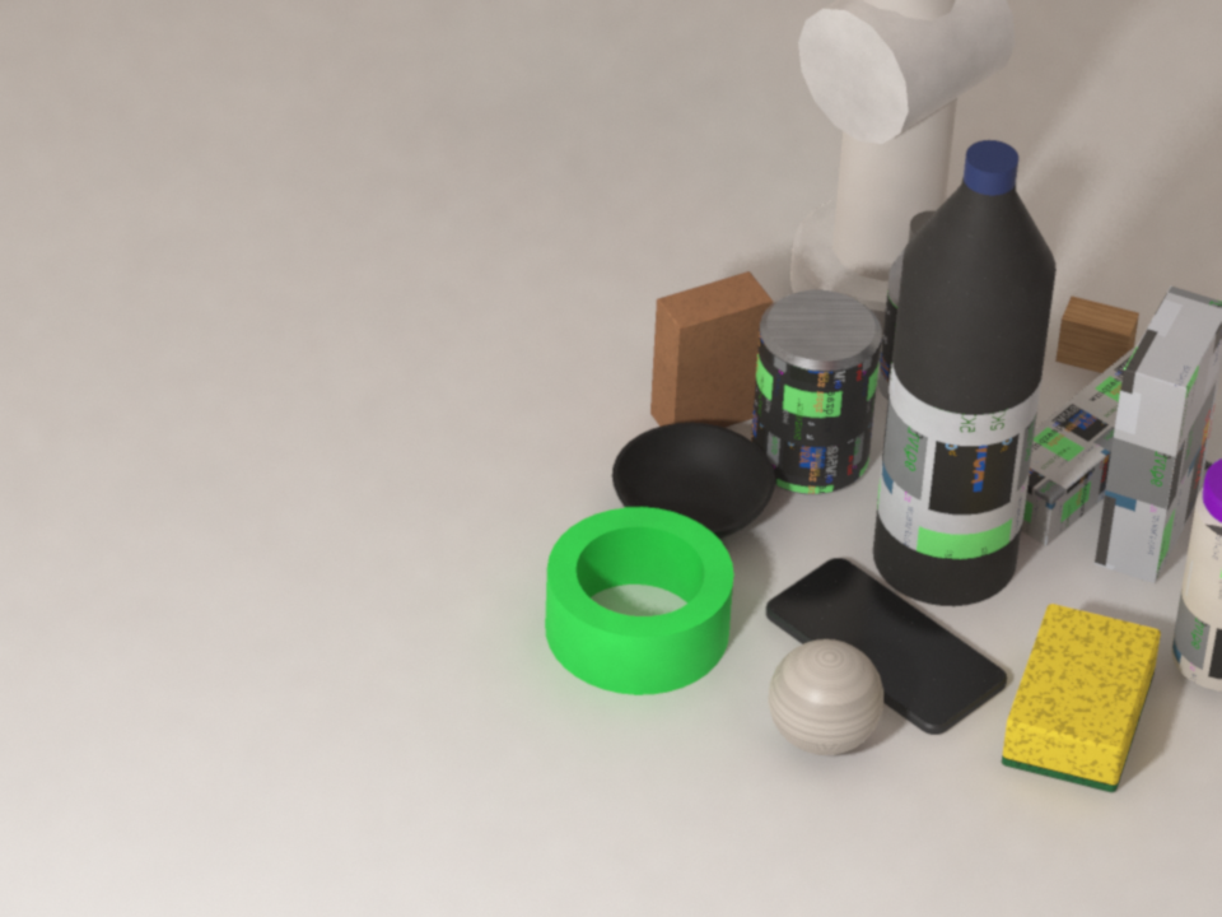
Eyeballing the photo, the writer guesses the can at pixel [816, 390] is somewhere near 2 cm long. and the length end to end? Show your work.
Distance ≈ 272.0 cm
Endpoints: (804, 492), (824, 291)
Size in the image = sqrt((824 - 804)^2 + (492 - 291)^2) = 202 px
Focal length ≈ 4440 px
Real size = distance * size in the image / focal length = 272.0 * 202 / 4440 = 12.4 cm
